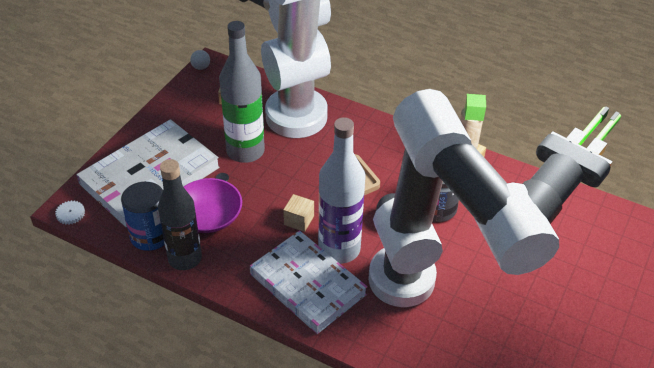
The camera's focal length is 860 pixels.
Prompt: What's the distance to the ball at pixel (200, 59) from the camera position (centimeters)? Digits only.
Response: 186

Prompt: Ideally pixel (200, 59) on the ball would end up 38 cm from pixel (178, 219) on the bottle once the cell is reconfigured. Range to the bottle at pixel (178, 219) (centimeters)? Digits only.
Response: 142

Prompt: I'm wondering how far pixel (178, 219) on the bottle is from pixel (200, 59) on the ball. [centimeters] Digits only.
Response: 55

